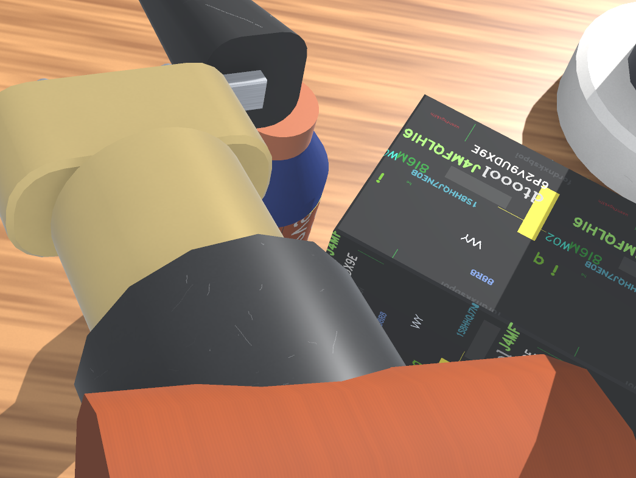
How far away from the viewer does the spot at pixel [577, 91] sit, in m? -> 0.621 m
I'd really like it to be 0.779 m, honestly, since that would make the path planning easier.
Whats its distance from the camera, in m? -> 0.621 m
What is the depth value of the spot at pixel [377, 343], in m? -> 0.284 m
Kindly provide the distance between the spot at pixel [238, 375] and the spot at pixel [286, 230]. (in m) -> 0.243 m
